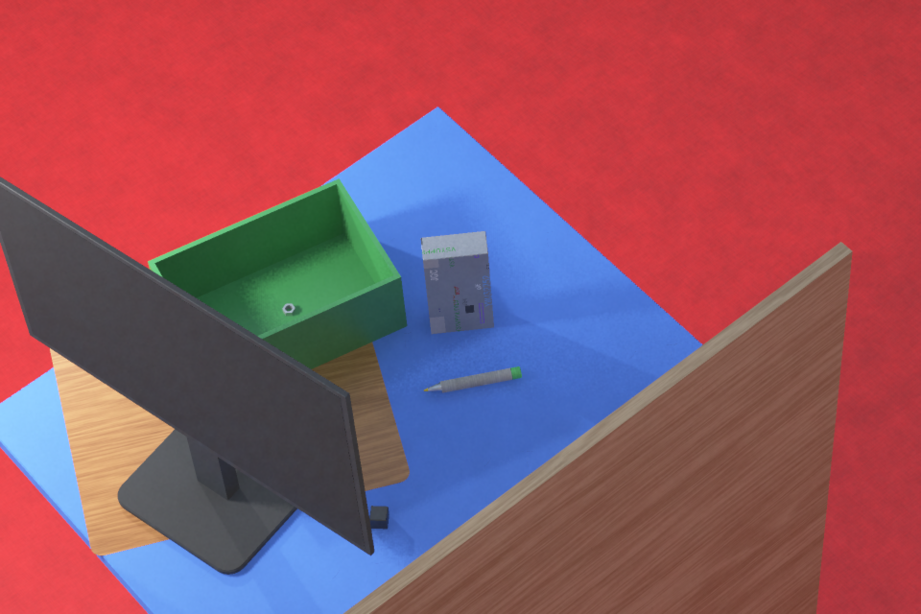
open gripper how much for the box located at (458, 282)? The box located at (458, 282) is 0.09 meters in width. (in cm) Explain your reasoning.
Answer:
Real size = 9.0 cm (given)
There's nothing to calculate: the width is 9.0 cm.
